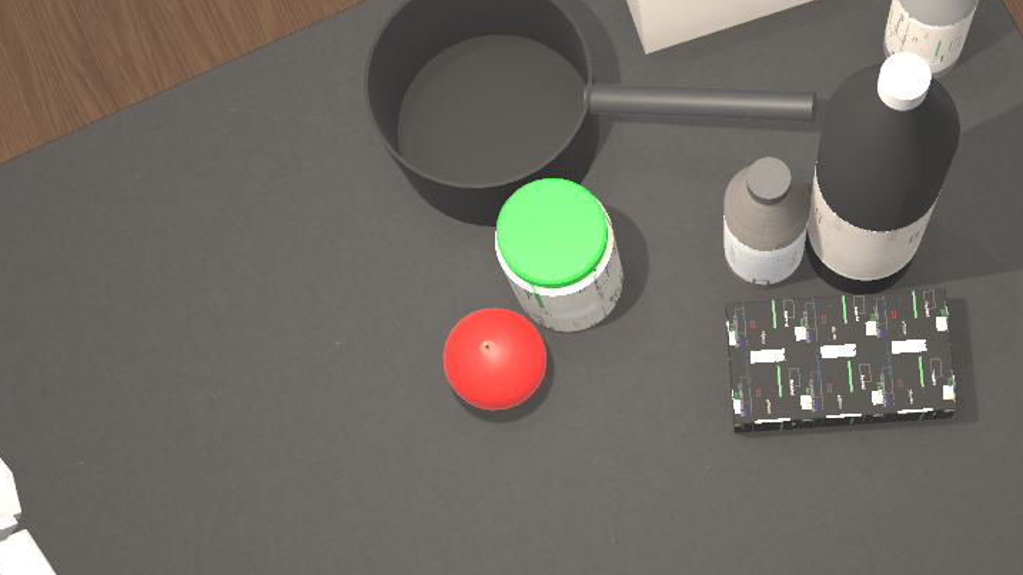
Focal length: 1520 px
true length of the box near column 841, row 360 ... 168 millimetres
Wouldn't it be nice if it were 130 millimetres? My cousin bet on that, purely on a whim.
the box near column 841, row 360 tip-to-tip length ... 168 millimetres
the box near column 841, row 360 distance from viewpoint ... 1145 millimetres
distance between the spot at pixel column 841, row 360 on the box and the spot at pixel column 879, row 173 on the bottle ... 221 millimetres
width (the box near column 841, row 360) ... 98 millimetres
